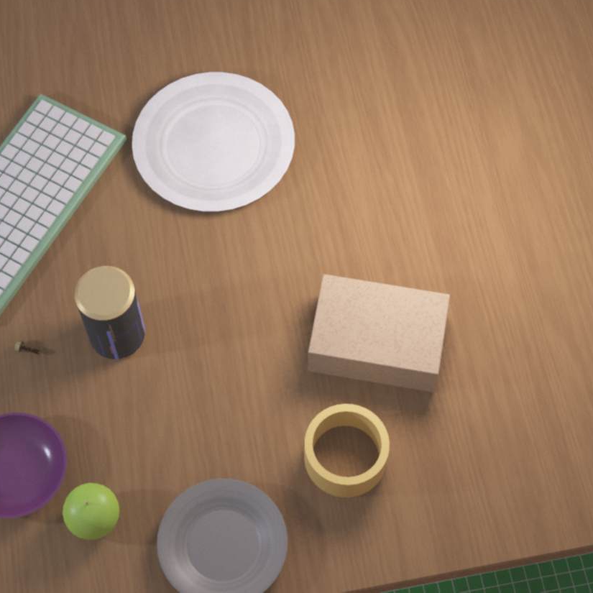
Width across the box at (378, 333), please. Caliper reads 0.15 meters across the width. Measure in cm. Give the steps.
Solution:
Actual size = 15.0 cm (from the question)
There's nothing to calculate: the width is 15.0 cm.
